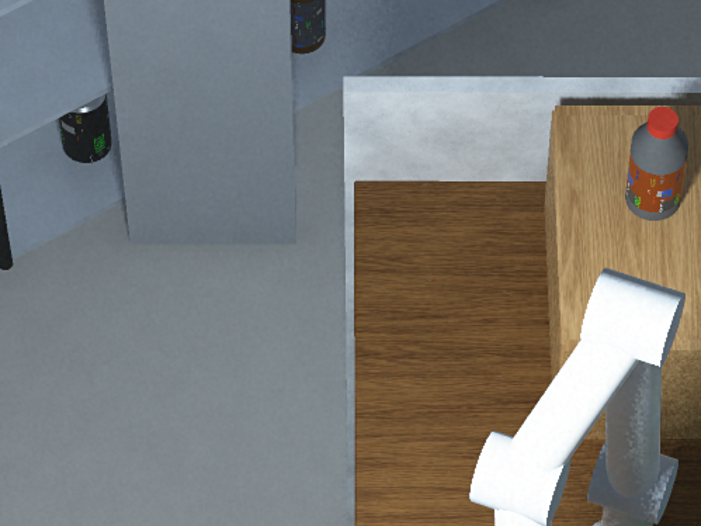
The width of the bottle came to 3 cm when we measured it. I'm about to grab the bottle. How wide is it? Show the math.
True size = 3.0 cm (as stated)
Answer: 3.0 cm
